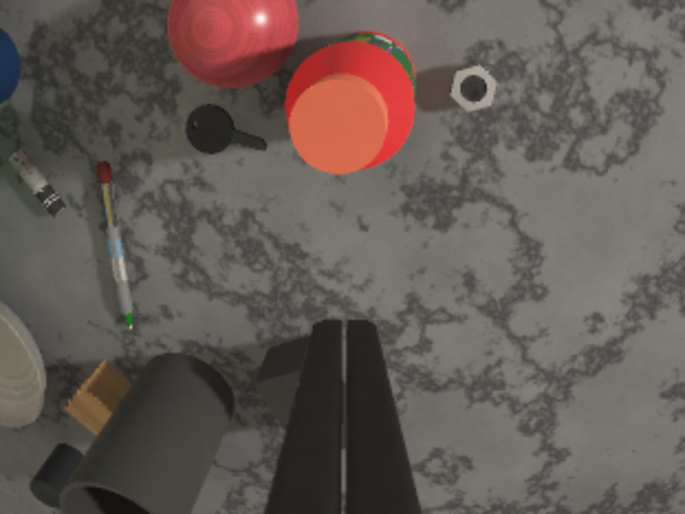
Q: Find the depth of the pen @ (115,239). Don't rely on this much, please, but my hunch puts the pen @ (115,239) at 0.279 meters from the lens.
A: 0.314 meters
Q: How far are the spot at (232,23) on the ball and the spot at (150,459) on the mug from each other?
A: 0.209 meters
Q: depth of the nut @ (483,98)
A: 0.253 meters
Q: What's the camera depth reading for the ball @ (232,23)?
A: 0.209 meters
